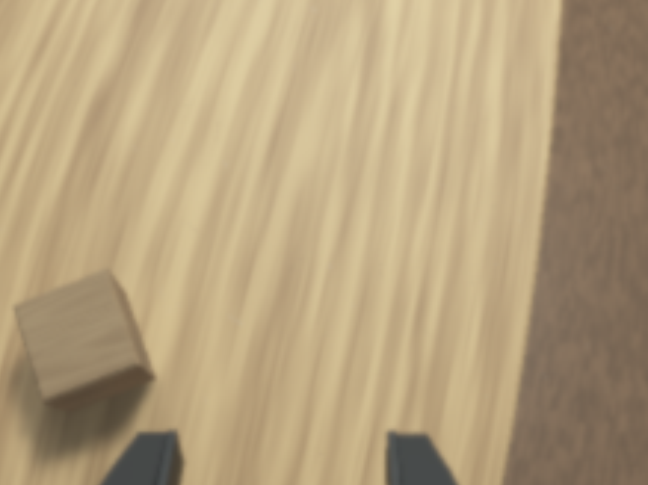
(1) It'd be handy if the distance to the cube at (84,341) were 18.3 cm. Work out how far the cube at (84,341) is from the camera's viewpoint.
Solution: 23 cm.
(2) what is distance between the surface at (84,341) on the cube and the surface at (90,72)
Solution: 13.6 cm.
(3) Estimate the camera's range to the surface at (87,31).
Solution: 31.2 cm.
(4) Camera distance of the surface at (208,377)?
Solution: 26.6 cm.
